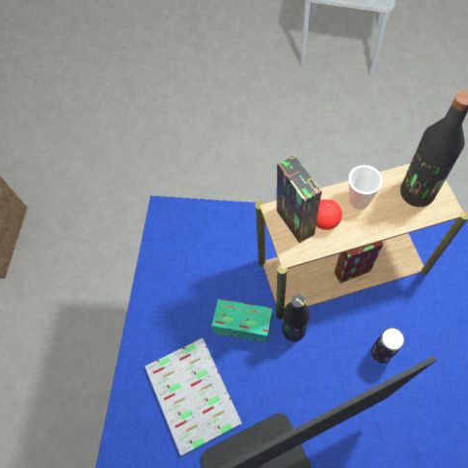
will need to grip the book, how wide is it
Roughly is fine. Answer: 0.15 meters
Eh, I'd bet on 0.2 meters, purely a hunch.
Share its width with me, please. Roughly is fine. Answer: 0.15 meters
